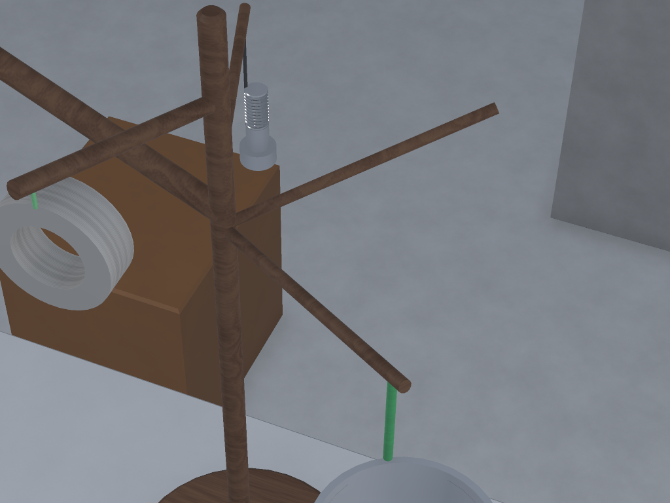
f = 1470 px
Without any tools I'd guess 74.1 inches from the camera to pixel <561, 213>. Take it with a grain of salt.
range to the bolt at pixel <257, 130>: 28.5 inches
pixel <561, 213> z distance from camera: 90.9 inches
